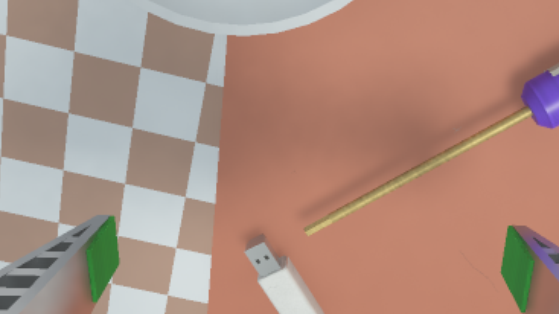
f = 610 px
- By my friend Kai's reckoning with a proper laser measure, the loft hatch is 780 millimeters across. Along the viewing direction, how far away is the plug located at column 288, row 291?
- 216 millimeters
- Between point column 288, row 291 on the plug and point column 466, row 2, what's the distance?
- 114 millimeters
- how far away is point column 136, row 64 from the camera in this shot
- 199 millimeters
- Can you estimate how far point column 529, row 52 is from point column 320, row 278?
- 107 millimeters
